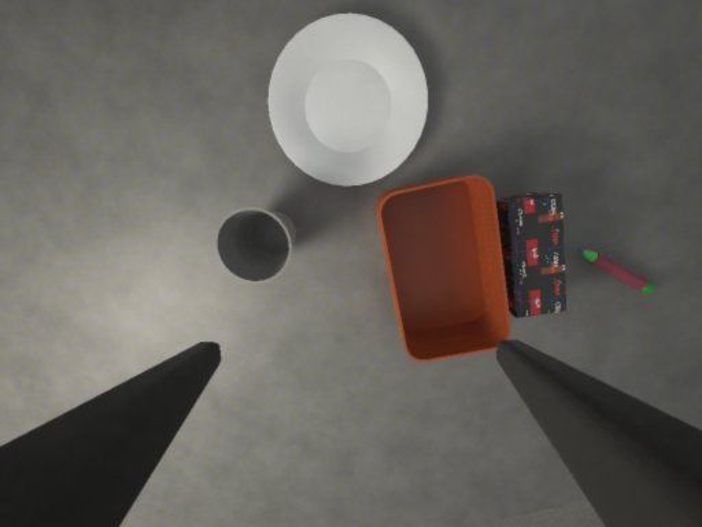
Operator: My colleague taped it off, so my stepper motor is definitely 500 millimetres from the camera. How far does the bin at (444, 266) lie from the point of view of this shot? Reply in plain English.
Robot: Looks like 456 millimetres.
